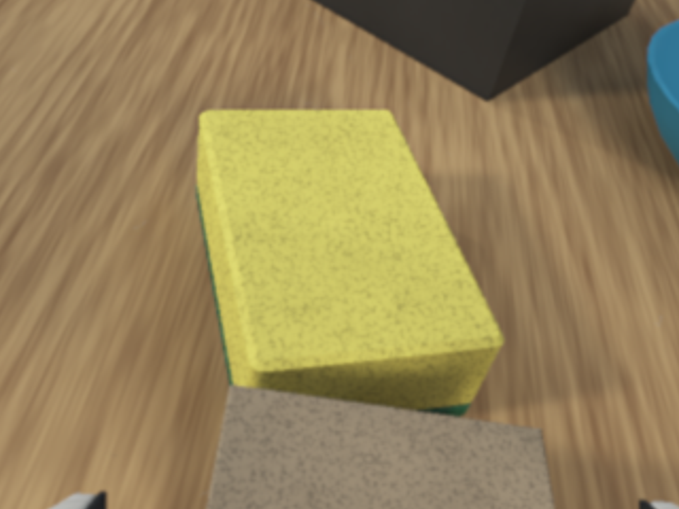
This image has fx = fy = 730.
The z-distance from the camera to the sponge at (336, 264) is 21 cm.
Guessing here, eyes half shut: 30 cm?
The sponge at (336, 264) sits 21 cm from the camera.
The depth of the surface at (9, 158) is 27 cm.
